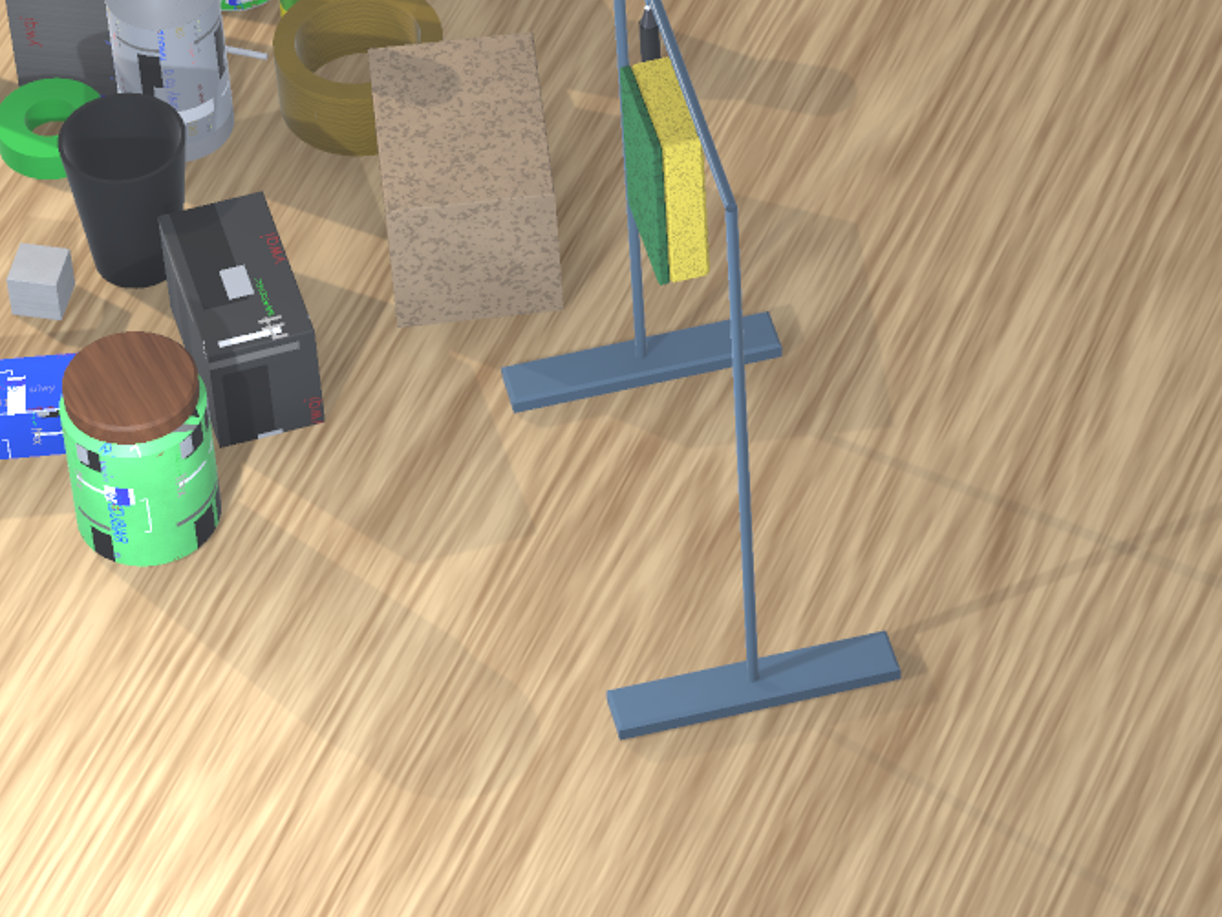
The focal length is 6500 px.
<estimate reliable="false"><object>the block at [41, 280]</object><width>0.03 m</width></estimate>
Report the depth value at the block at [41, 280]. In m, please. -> 3.8 m
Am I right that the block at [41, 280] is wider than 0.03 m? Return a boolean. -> true
